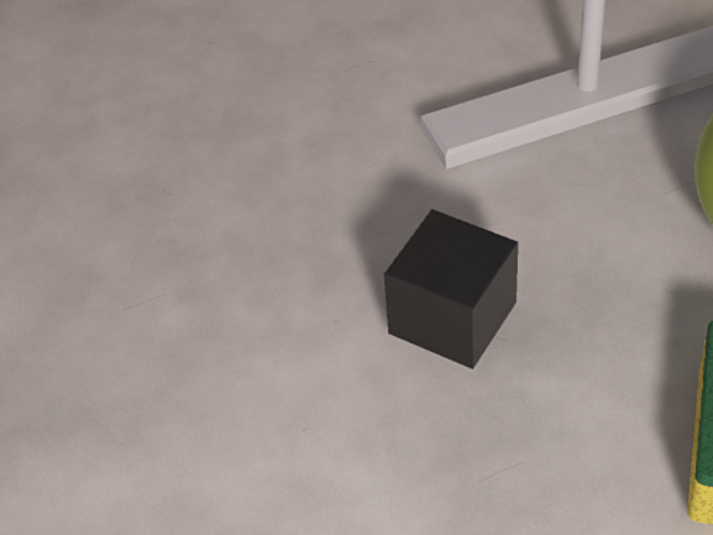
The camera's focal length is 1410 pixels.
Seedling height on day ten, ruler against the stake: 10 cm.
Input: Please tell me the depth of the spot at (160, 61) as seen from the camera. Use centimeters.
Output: 72
